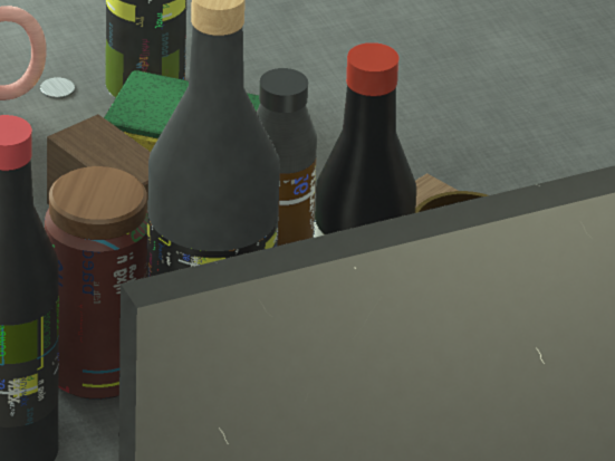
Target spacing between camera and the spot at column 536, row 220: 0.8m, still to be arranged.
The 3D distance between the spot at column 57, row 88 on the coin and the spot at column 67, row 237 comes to 0.35m.
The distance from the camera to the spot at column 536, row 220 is 2.08m.
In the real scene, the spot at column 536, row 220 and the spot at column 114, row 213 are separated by 0.54m, point to point.
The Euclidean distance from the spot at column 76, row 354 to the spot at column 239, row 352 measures 0.59m.
